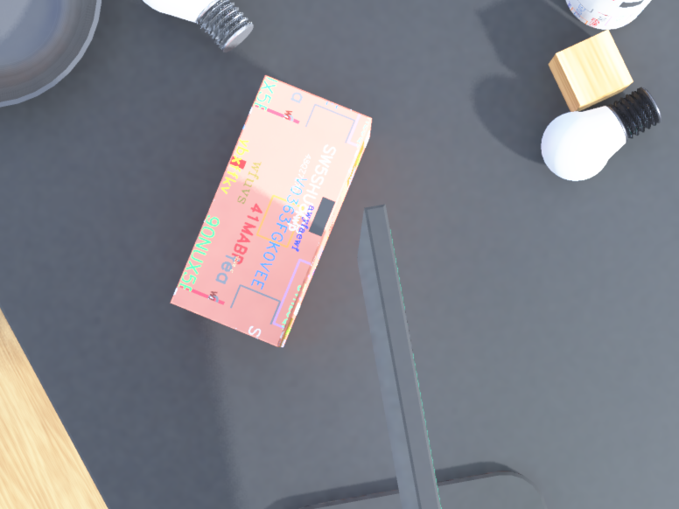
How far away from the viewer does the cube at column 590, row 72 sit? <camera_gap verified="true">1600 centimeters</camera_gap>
I think there's been a mix-up: it looks like 92.5 centimeters, not 1600 centimeters.
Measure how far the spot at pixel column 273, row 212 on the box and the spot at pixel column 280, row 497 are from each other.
around 18.7 centimeters
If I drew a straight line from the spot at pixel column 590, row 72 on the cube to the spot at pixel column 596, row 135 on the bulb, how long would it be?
around 3.9 centimeters
